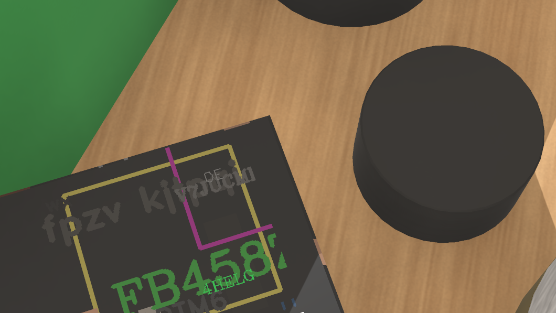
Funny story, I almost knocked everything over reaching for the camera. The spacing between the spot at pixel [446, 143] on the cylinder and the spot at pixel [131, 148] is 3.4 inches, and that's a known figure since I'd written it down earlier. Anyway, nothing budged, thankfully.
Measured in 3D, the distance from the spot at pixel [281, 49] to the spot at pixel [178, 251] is 4.4 inches.
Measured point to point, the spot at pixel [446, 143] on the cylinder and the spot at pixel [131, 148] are 3.4 inches apart.
